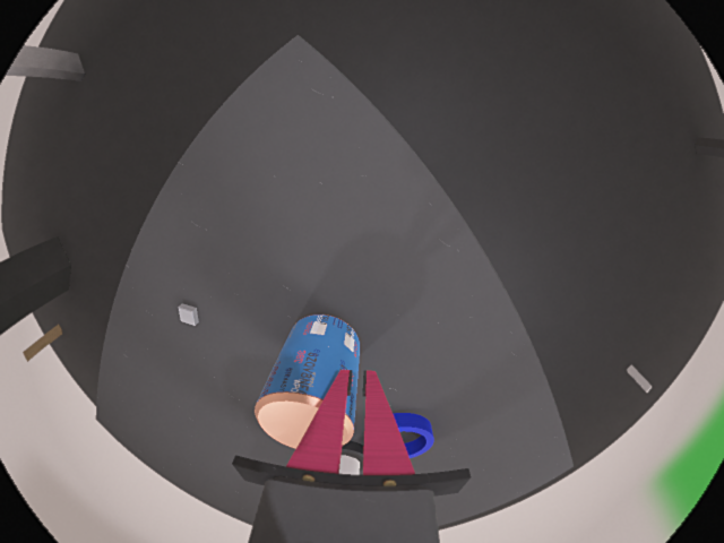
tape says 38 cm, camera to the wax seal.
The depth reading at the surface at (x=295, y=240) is 21.8 cm.
